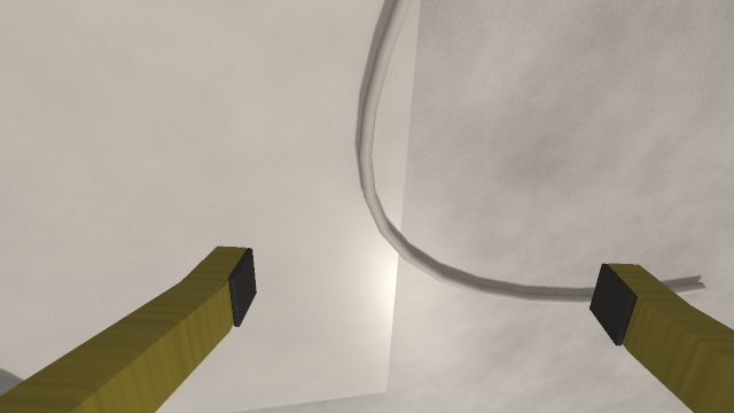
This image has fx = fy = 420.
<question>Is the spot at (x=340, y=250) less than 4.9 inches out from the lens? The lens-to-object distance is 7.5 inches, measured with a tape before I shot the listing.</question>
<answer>No</answer>
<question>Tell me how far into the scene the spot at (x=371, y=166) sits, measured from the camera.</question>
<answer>~6.4 inches</answer>
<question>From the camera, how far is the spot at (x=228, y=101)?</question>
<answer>~5.6 inches</answer>
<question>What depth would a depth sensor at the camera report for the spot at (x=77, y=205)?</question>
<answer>~6.2 inches</answer>
